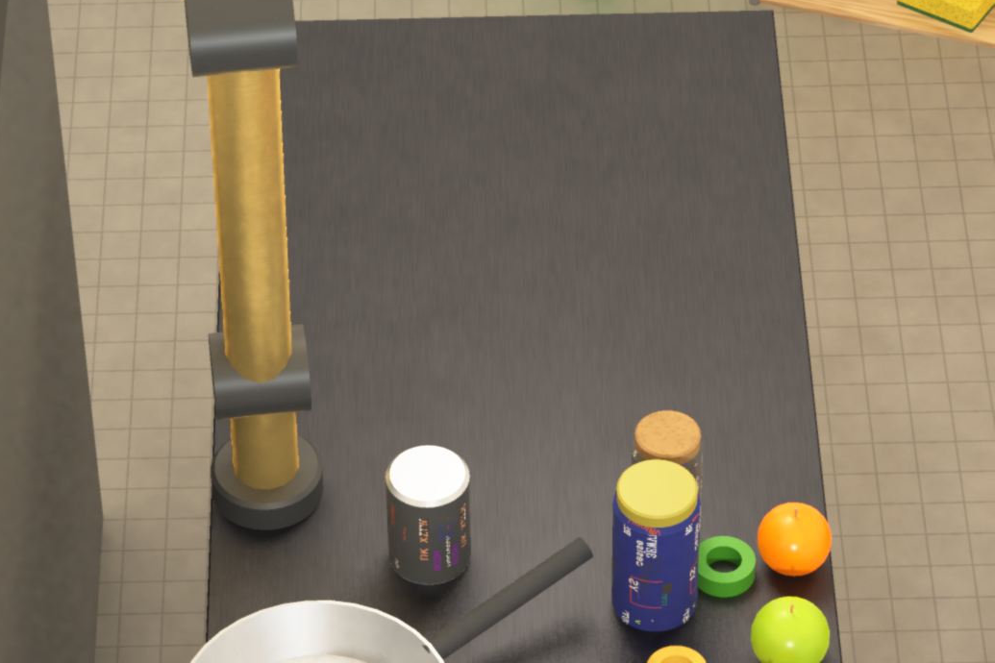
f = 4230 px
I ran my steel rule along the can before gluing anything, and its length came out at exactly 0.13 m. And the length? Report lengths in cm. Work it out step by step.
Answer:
Real size: about 13.0 cm (as stated)
Answer: 13.0 cm
